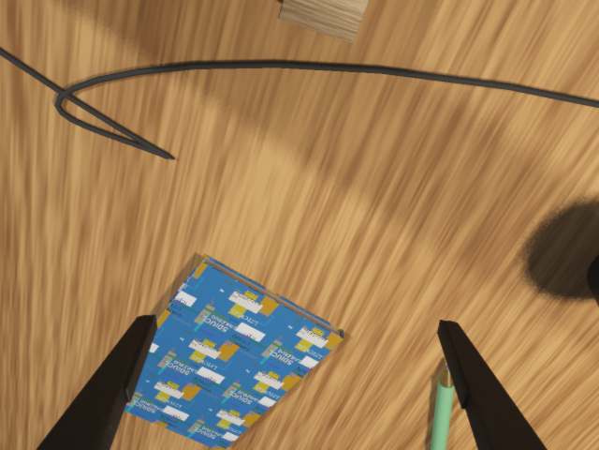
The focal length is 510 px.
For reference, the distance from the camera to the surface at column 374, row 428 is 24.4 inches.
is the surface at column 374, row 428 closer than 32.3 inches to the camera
yes
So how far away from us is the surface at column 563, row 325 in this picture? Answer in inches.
20.6
